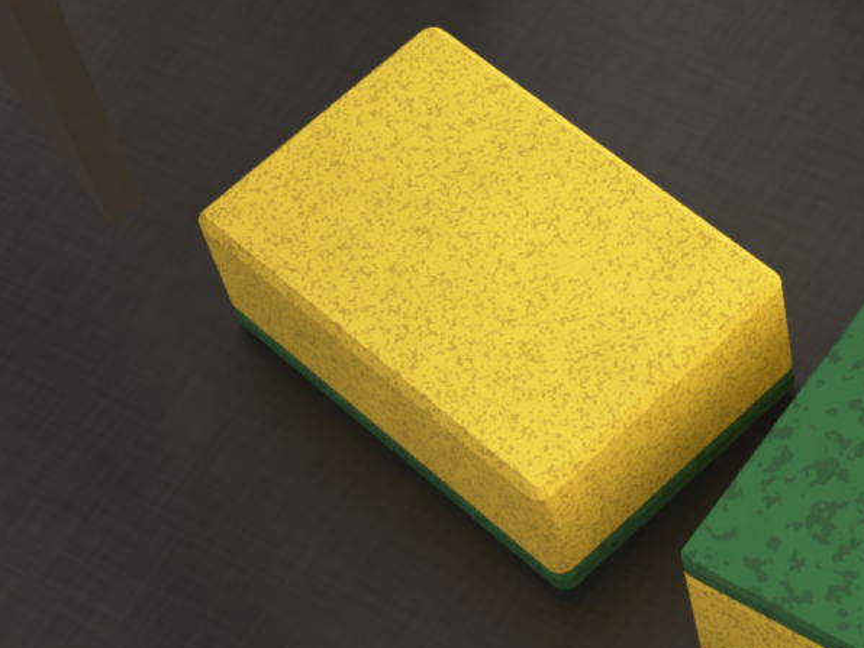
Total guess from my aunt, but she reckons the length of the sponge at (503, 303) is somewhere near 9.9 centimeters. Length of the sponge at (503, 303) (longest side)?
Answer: 11.6 centimeters
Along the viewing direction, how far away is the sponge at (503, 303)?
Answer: 60.7 centimeters
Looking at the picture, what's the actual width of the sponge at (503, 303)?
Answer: 7.9 centimeters
